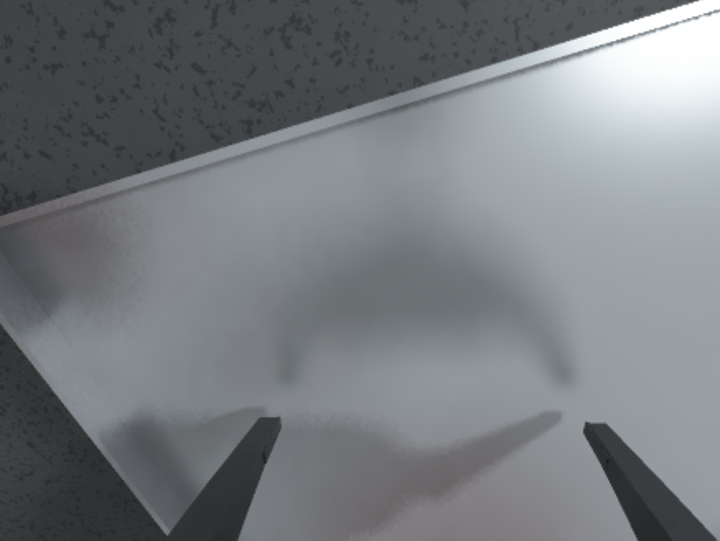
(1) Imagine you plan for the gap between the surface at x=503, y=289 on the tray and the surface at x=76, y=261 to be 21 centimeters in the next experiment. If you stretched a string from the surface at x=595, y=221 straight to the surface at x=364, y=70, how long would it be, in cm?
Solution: 8.2
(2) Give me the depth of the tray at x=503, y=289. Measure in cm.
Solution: 13.6
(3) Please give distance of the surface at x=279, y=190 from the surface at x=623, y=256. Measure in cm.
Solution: 11.1
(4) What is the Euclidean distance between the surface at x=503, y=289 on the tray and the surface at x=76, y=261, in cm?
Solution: 14
